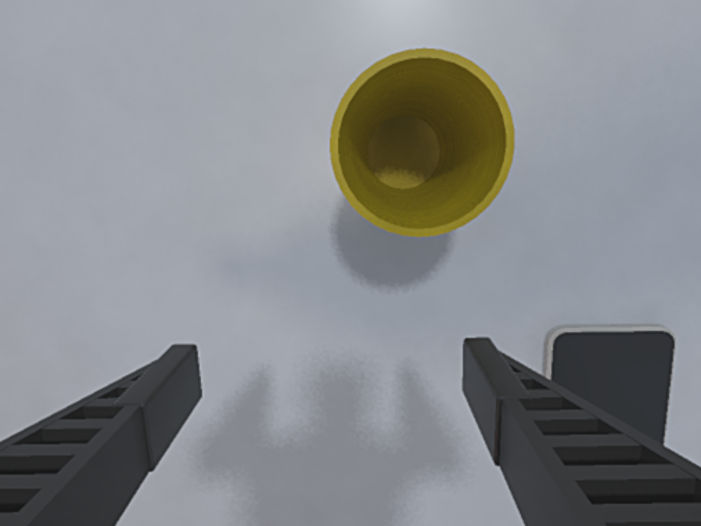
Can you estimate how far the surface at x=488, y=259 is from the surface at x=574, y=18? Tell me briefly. Just about 13.7 cm.
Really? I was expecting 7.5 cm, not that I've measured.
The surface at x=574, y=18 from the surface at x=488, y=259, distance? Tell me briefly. Just about 13.7 cm.
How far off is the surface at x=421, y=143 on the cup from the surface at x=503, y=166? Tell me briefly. About 9.5 cm, straight-line.
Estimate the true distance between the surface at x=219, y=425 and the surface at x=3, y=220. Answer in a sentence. I get 18.5 cm.
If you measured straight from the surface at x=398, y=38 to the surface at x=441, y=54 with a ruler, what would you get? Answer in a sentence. That's roughly 10.2 cm.
